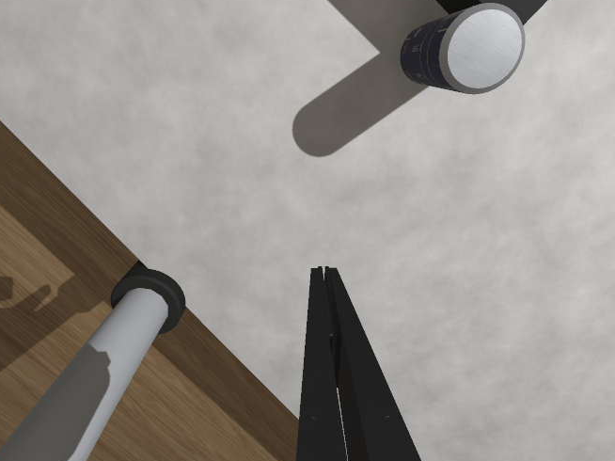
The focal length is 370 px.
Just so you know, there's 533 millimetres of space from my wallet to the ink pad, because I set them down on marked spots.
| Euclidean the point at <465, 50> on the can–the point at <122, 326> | 394 millimetres. |
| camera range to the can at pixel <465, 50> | 236 millimetres. |
